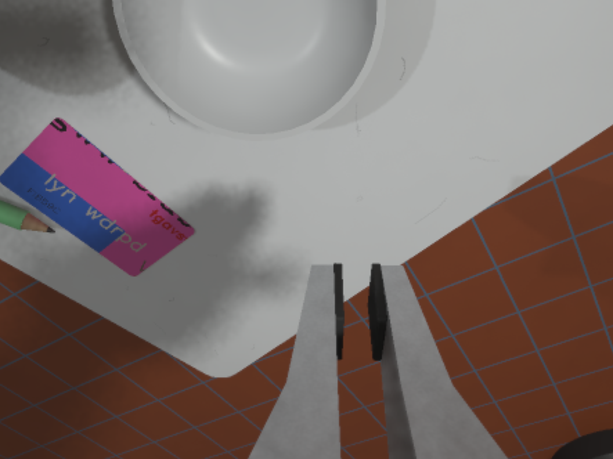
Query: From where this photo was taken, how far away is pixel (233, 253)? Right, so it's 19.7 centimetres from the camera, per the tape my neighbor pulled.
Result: 19.7 centimetres
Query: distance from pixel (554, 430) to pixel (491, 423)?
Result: 3.8 centimetres
